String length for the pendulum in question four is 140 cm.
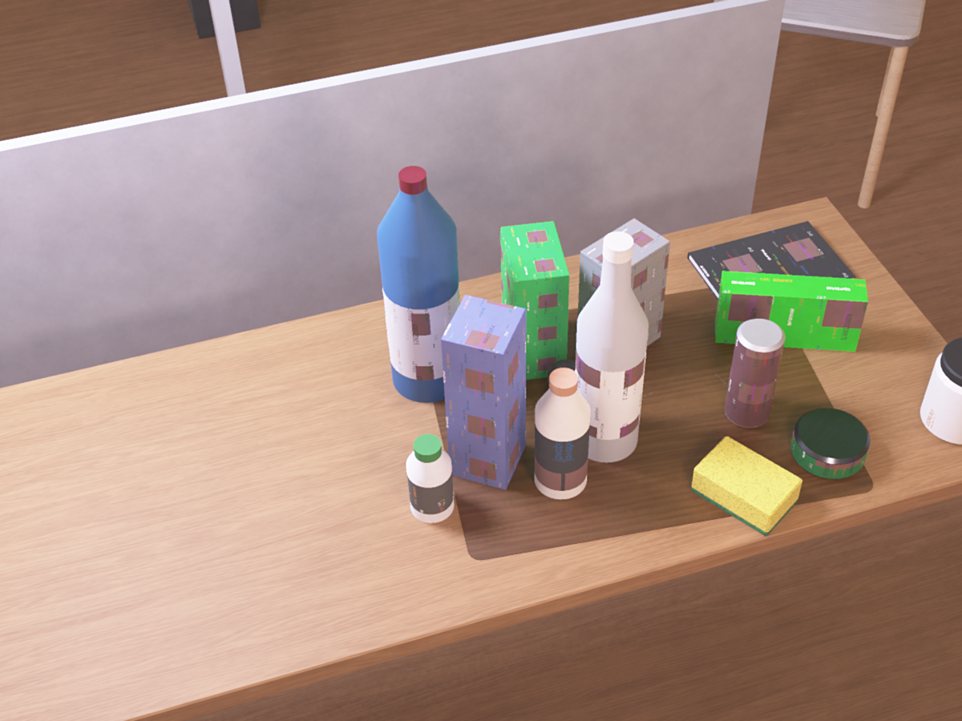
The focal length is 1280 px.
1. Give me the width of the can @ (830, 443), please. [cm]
Around 8 cm.
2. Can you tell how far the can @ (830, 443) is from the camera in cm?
Around 145 cm.
